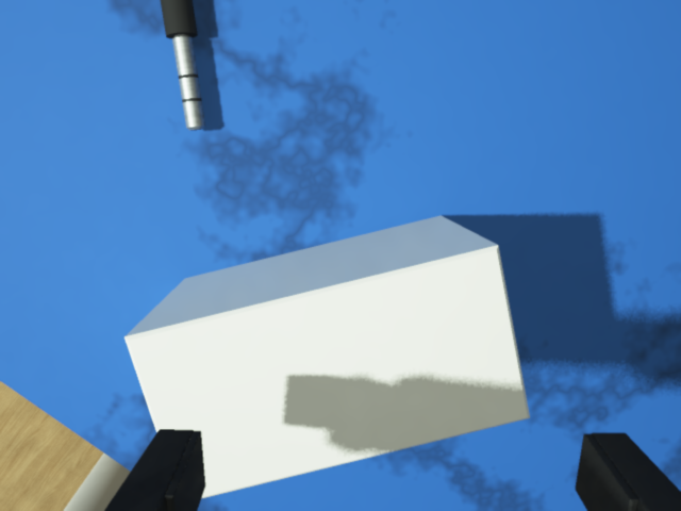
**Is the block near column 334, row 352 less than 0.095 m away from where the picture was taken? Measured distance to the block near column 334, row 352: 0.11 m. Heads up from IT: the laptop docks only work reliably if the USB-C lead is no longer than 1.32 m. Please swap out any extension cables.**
no

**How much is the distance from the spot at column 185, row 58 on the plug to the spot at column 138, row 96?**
0.019 m

